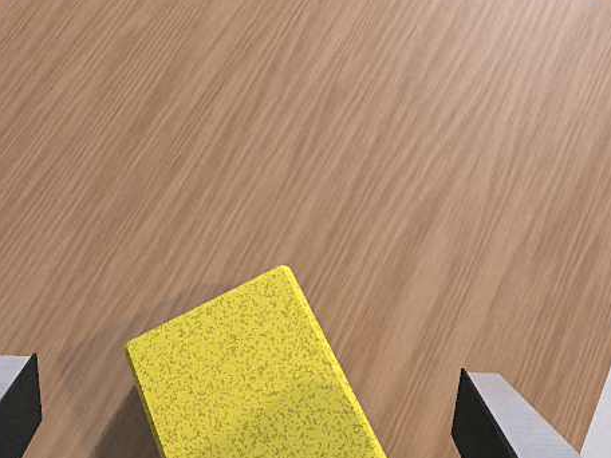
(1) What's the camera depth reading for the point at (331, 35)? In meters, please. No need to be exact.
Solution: 0.24
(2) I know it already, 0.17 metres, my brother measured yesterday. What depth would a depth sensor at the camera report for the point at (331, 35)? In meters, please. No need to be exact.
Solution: 0.17
